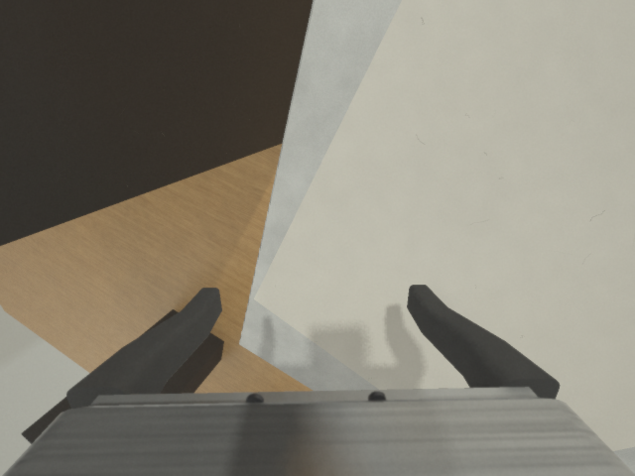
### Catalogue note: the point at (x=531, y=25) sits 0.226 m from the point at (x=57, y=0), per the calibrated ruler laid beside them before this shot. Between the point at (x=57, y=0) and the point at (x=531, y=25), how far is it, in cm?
22.6 cm

